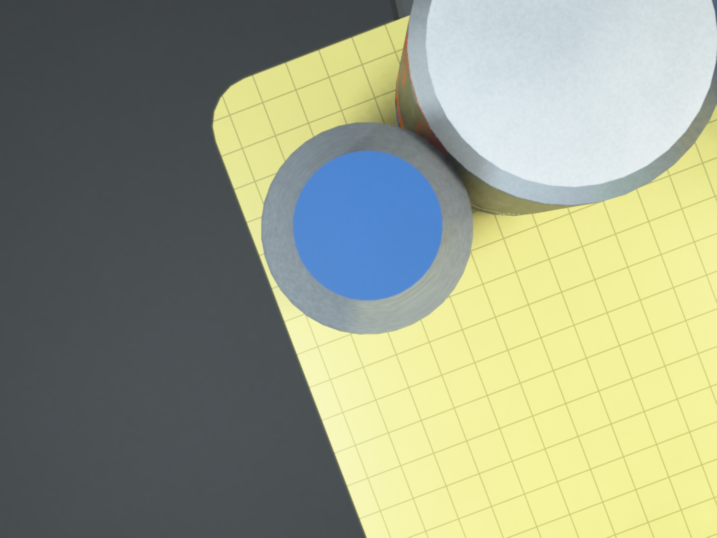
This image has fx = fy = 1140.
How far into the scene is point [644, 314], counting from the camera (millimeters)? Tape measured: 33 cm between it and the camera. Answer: 330mm
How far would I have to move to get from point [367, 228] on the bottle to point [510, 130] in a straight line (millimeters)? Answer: 45mm
